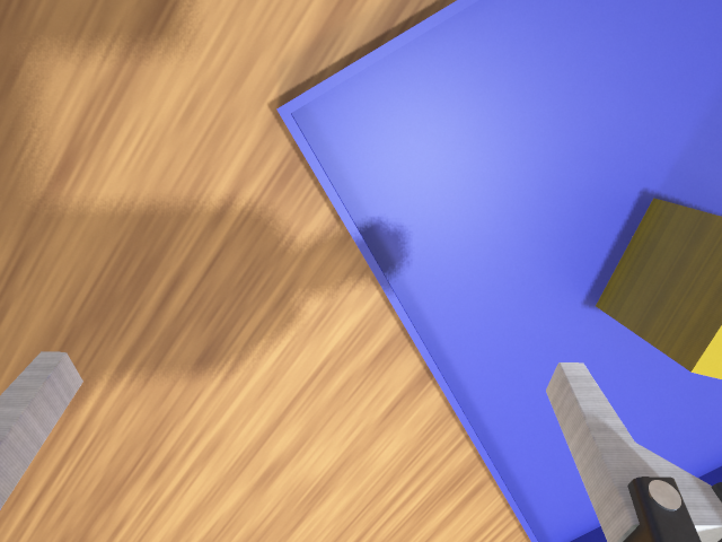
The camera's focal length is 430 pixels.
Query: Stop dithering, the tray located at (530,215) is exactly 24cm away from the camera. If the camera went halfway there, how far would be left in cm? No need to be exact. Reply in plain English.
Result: It works out to 12cm.
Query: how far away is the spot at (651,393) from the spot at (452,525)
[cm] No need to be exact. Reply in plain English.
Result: The direct distance between the spot at (452,525) and the spot at (651,393) works out to 18cm.
